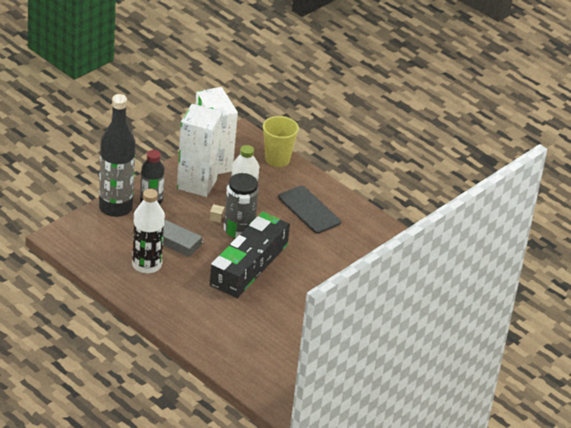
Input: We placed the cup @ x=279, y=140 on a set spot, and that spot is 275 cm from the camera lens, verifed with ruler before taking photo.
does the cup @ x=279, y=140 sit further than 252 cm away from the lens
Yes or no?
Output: yes
